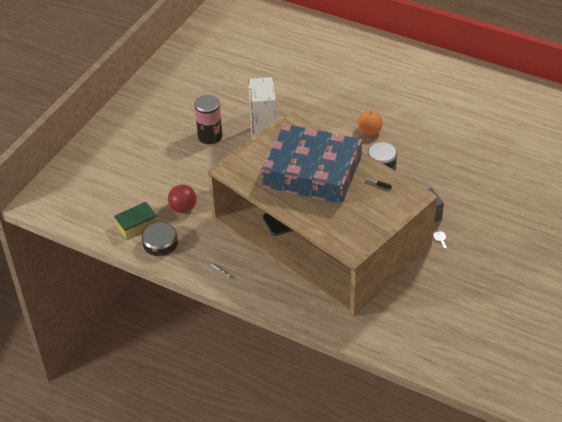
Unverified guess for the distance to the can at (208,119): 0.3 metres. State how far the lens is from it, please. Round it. The depth at the can at (208,119) is 2.9 metres.
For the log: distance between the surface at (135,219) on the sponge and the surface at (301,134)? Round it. Straight-line distance, the surface at (135,219) on the sponge to the surface at (301,134): 0.5 metres.
